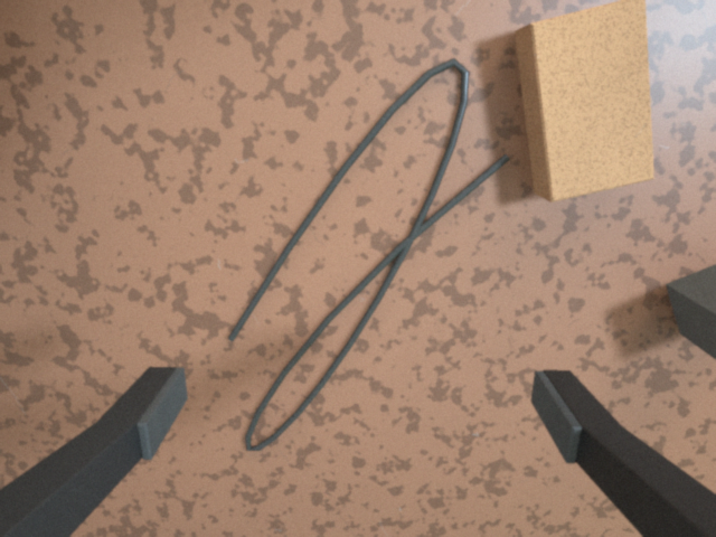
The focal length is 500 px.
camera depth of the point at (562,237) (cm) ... 23.4
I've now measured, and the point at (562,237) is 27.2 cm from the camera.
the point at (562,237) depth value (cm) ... 27.2
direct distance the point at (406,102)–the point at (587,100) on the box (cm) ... 8.4
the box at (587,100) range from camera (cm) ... 22.5
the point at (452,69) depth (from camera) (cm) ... 24.5
